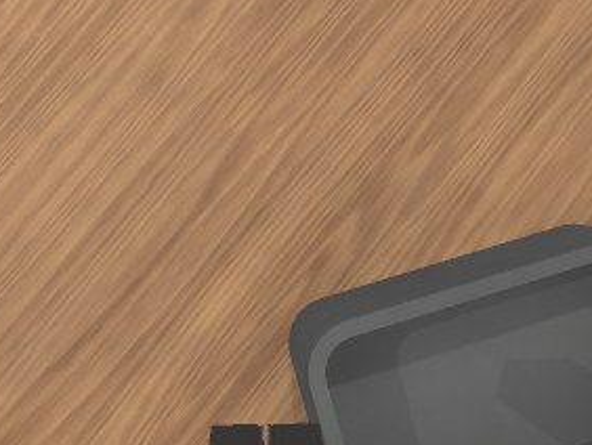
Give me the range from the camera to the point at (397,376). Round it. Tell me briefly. Estimated at 0.31 m.
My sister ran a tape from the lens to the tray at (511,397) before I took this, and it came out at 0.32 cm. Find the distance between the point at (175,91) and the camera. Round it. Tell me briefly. I'd estimate 0.29 m.
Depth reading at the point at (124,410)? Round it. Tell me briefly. Its depth is about 0.29 m.
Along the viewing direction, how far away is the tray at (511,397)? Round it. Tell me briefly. About 0.32 m, going by the photo. Is 0.32 cm a typo?
